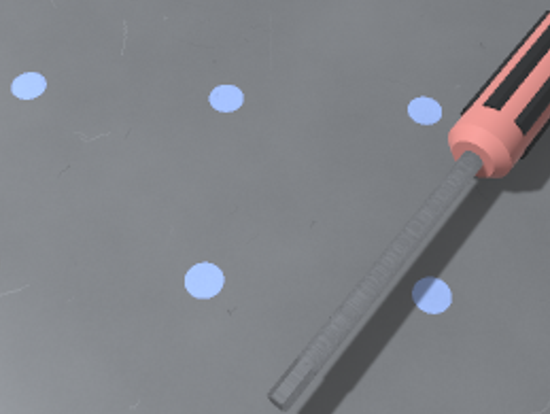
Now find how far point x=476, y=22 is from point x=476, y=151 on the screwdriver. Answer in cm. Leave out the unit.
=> 6
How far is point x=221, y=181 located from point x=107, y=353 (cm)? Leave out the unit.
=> 5
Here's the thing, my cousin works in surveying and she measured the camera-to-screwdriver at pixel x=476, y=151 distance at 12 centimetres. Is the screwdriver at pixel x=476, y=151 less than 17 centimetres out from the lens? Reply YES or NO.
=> YES
